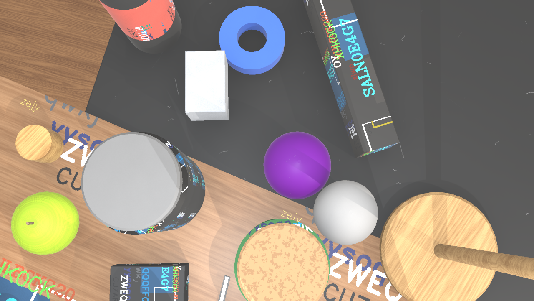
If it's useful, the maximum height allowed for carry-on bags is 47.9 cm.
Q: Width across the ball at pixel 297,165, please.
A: 6.4 cm
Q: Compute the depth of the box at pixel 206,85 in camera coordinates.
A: 49.1 cm
